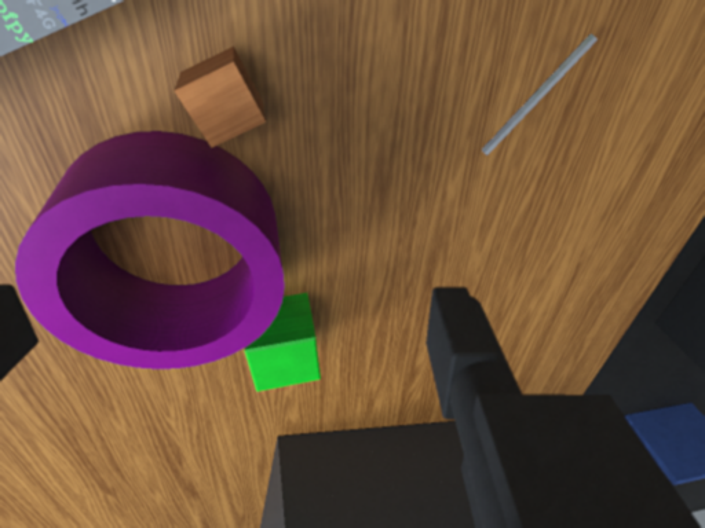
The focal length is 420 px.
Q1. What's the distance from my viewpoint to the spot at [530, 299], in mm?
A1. 313 millimetres

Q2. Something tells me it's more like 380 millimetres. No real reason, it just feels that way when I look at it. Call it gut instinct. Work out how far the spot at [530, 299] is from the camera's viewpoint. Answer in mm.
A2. 313 millimetres

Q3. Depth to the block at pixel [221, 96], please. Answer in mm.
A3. 158 millimetres

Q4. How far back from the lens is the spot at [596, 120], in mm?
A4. 227 millimetres

